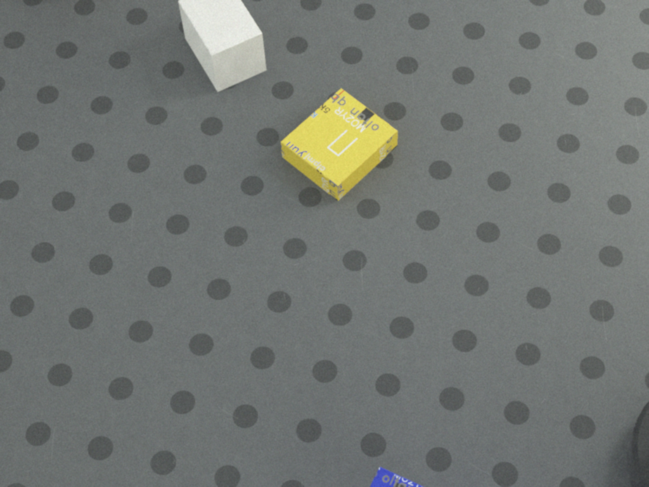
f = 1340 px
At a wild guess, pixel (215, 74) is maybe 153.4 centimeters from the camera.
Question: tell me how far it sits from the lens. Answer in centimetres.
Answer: 130.9

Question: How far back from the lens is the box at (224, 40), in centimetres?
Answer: 128.9

